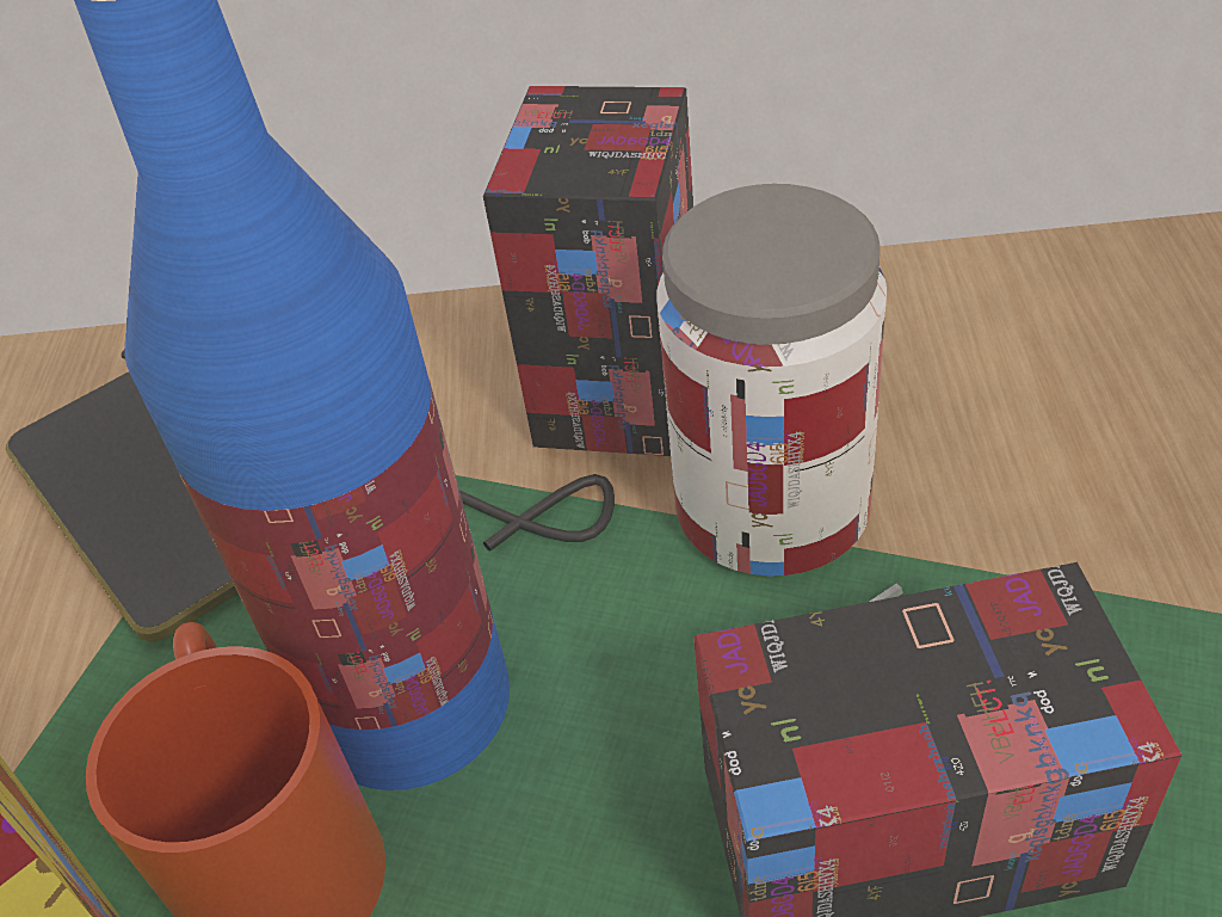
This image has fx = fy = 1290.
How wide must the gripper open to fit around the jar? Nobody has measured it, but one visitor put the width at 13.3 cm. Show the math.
Distance ≈ 45.2 cm
Endpoints: (664, 379), (880, 379)
Apparent size = 880 − 664 = 216 px
Real size = distance × apparent size ÷ focal length = 45.2 × 216 ÷ 1290 = 7.6 cm
